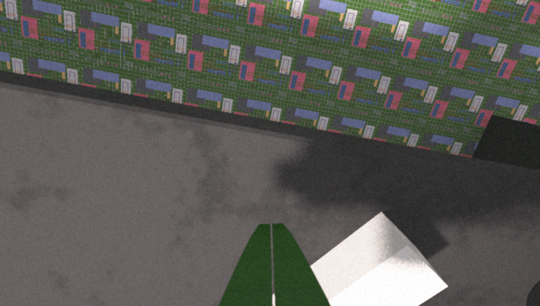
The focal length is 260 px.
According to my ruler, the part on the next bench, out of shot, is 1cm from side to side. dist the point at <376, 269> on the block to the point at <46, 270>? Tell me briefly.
My estimate is 18.3cm.
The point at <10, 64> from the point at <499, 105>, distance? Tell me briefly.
Roughly 150.1cm.
